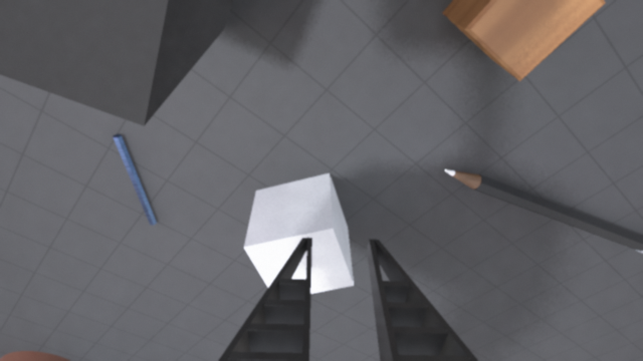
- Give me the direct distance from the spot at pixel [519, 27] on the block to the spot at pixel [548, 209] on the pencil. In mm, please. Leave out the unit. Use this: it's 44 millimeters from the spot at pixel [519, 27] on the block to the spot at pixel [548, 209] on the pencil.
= 44
